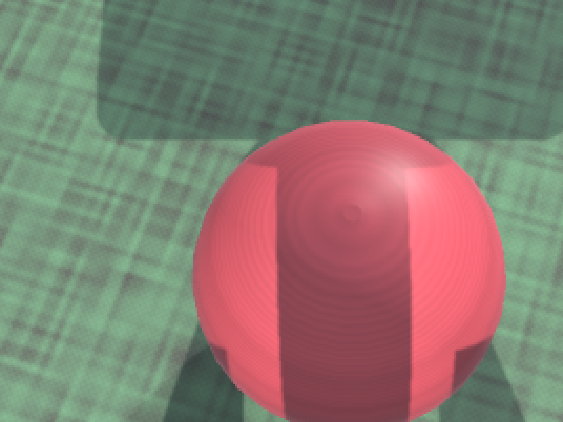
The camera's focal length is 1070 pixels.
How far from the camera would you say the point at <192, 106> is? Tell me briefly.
Close to 18 centimeters.
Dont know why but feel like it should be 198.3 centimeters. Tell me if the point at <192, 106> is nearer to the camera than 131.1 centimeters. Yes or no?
yes
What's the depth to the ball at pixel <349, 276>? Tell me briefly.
Around 12.3 centimeters.
